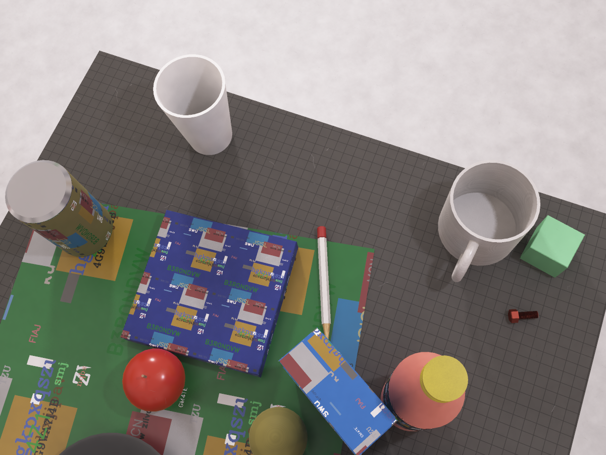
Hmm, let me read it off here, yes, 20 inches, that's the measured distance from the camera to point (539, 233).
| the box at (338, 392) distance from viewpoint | 15 inches |
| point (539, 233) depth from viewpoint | 20 inches |
